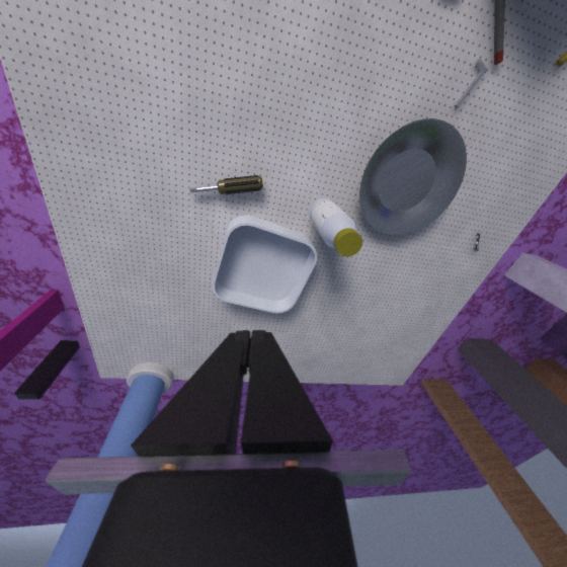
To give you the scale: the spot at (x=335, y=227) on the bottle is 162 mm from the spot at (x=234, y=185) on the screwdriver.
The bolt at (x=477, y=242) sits 474 mm from the camera.
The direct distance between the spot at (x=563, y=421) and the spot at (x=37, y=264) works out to 3160 mm.
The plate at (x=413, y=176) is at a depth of 390 mm.
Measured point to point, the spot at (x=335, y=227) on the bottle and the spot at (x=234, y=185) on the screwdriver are 162 mm apart.
